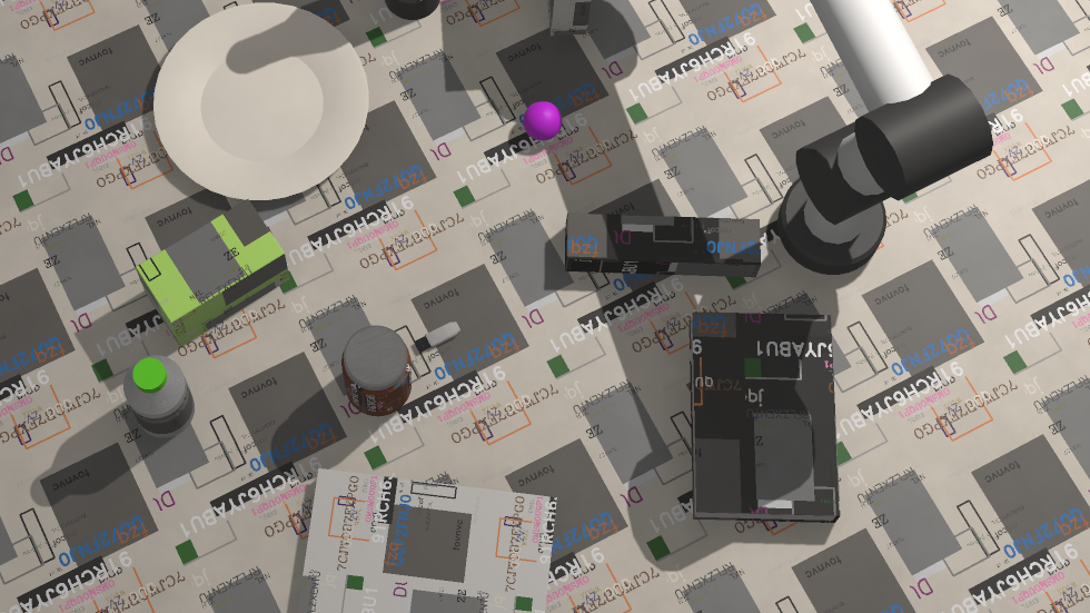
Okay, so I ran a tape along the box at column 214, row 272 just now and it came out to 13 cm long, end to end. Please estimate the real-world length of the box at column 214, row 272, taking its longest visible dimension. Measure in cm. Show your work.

Physical span ≈ 13.0 cm (from the question)
There's nothing to calculate: the length is 13.0 cm.
